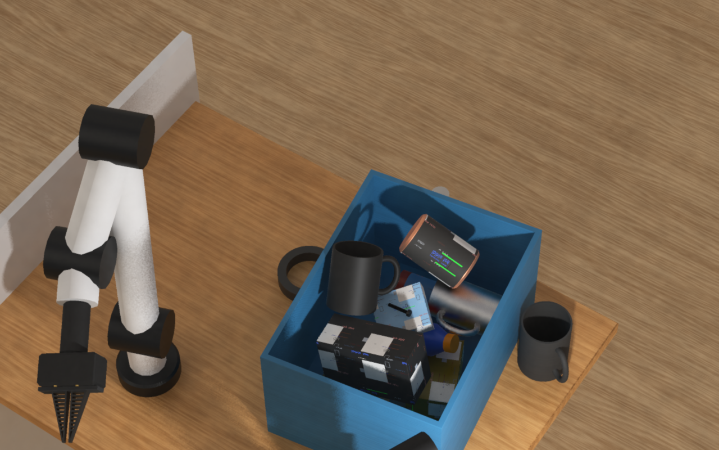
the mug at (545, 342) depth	9.6 ft.
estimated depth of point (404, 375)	9.2 ft.
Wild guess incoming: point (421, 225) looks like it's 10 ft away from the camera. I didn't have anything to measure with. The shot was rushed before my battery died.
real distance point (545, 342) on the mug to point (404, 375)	0.8 ft.
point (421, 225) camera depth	9.5 ft.
